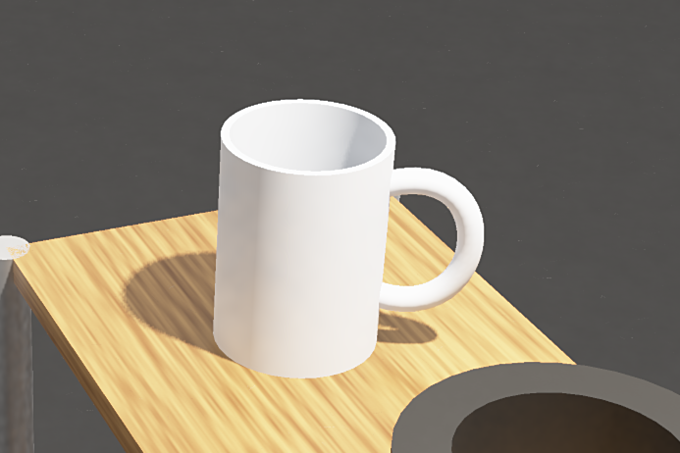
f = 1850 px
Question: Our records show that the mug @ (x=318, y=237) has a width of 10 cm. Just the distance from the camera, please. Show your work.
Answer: Real span: about 10.0 cm (given)
Edge pixels: (217, 235), (482, 246)
Span in pixels = sqrt((482 - 217)^2 + (246 - 235)^2) = 265 px
Depth = focal length * real span / span in pixels = 1850 * 10.0 / 265 = 69.8 cm
